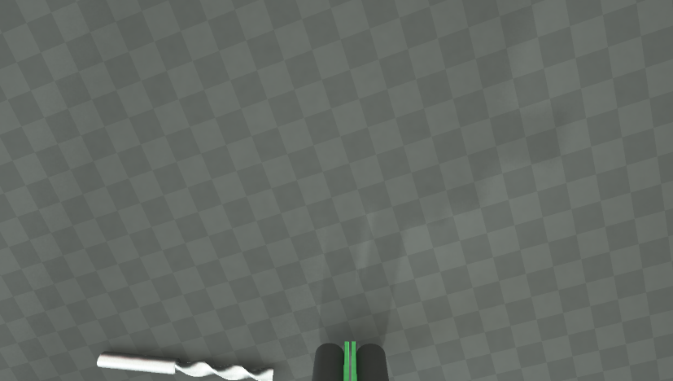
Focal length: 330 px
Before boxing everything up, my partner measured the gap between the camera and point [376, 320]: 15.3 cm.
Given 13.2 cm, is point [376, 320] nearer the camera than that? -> No.
